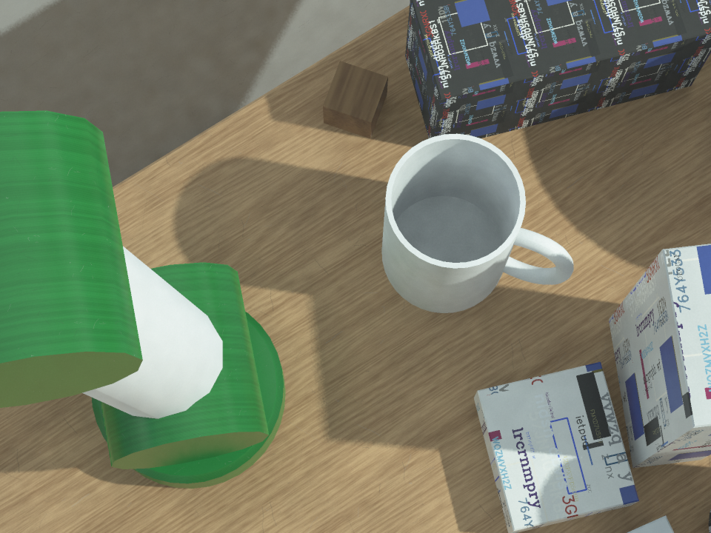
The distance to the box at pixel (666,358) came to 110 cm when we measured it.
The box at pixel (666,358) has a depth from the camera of 110 cm.
